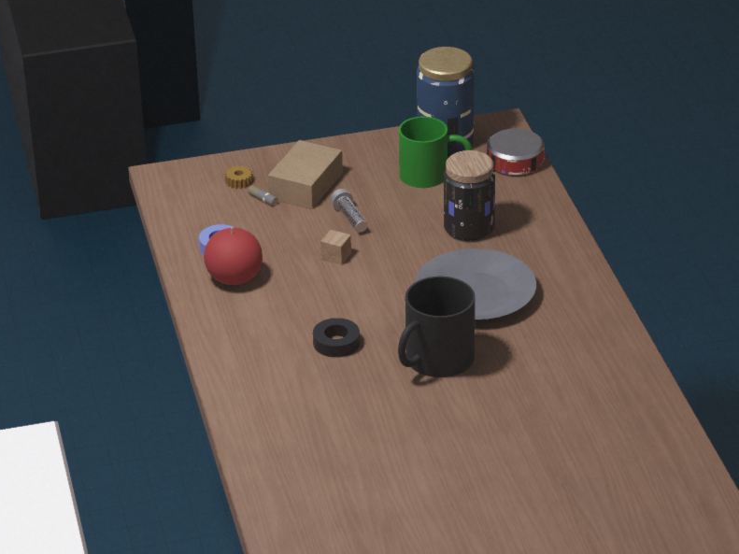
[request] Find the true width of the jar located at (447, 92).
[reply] 0.08 metres
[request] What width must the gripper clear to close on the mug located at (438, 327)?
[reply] 0.09 metres
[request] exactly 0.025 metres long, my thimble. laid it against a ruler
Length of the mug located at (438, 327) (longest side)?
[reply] 0.13 metres
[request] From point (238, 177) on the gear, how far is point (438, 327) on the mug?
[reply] 0.55 metres
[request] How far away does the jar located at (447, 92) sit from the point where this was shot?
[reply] 3.59 metres
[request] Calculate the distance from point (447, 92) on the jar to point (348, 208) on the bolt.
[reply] 0.24 metres
